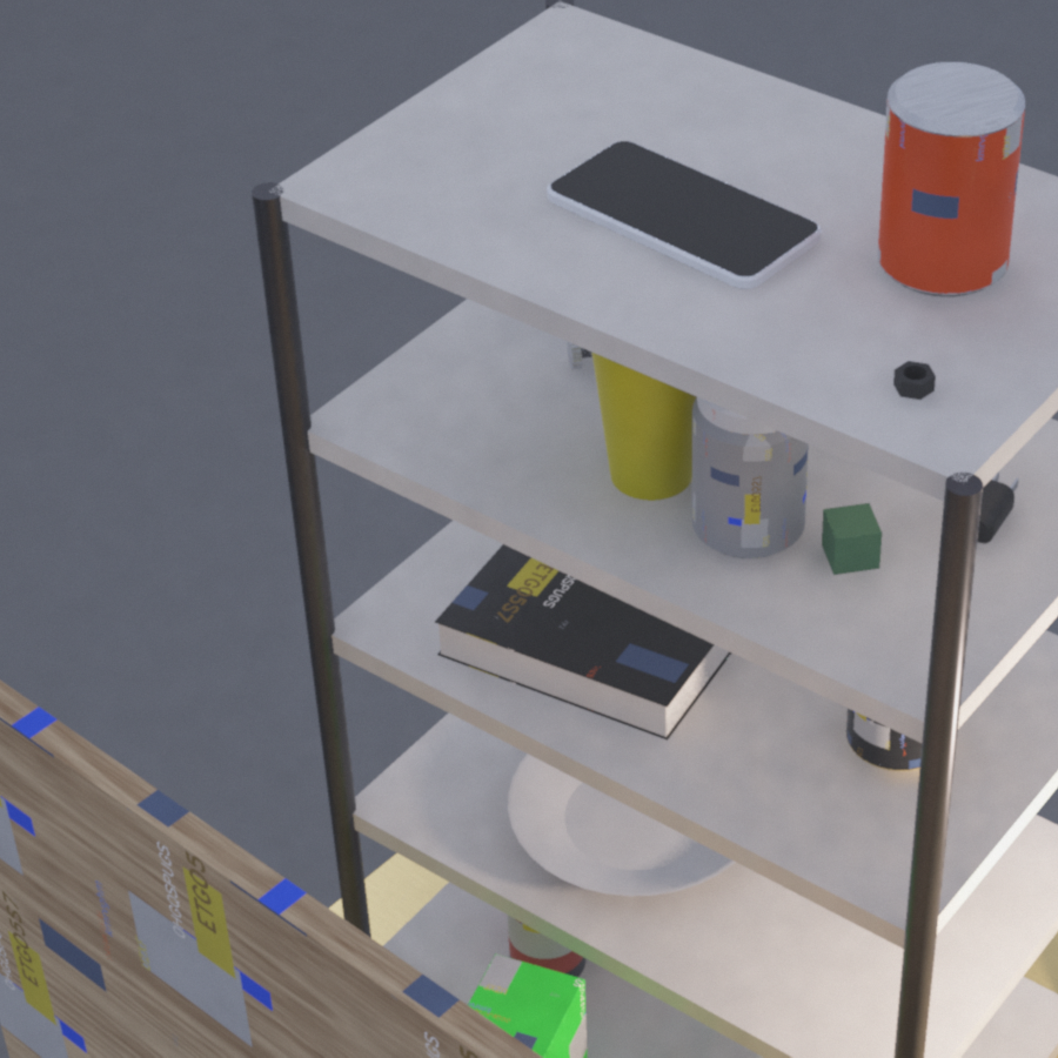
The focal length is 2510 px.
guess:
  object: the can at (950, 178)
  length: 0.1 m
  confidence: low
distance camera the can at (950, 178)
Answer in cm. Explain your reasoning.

Physical span ≈ 12.6 cm
Edge pixels: (943, 295), (958, 62)
Span in the image = sqrt((958 - 943)^2 + (295 - 62)^2) = 233 px
Distance = focal length * physical span / span in the image = 2510 * 12.6 / 233 = 135.7 cm
